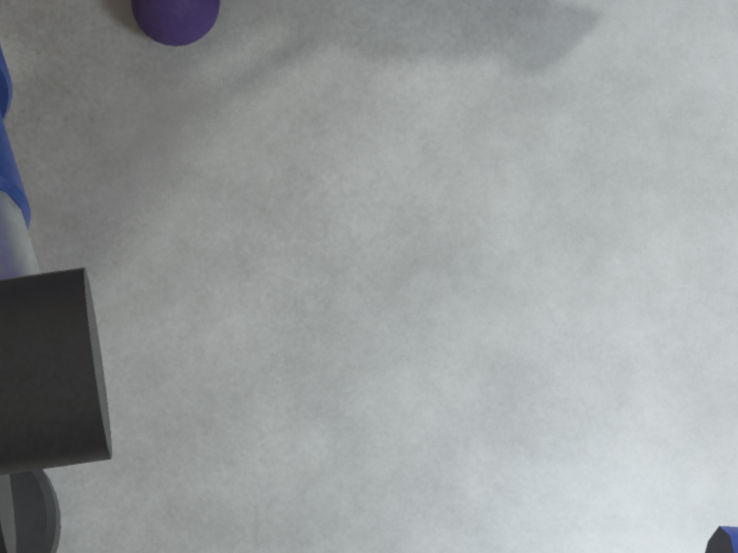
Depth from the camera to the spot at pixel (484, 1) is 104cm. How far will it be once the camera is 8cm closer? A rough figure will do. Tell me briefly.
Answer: That comes to 96cm.
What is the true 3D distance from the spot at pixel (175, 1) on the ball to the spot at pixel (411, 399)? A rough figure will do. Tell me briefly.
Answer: It comes to 20cm.
